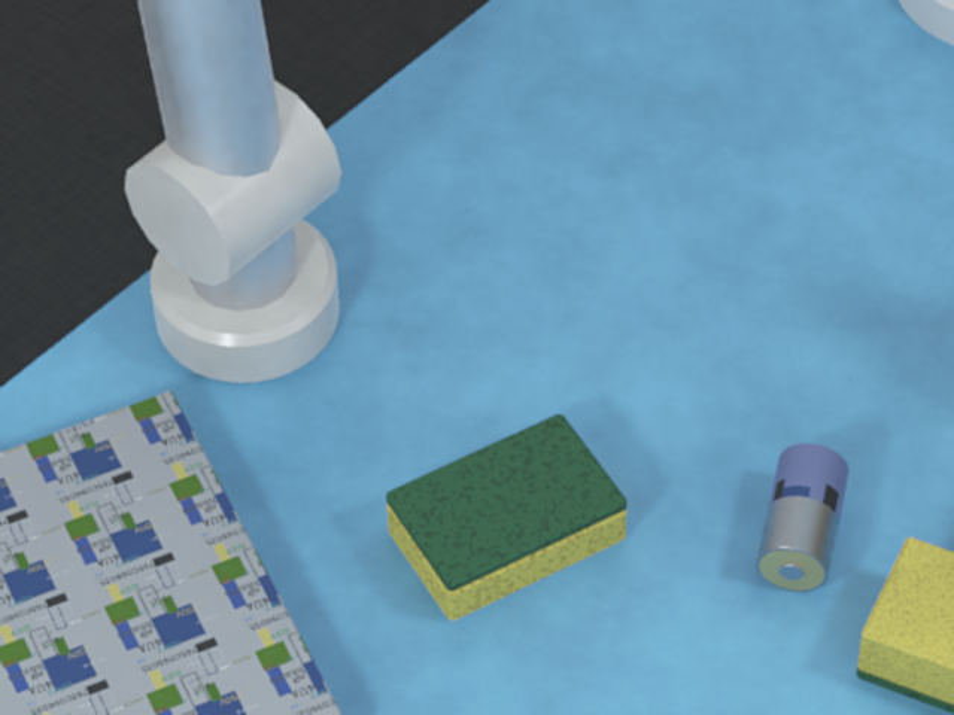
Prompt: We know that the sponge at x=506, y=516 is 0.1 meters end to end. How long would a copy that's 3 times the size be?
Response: 0.3 meters

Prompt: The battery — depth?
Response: 1.46 meters

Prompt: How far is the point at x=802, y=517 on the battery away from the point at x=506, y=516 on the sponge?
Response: 0.14 meters

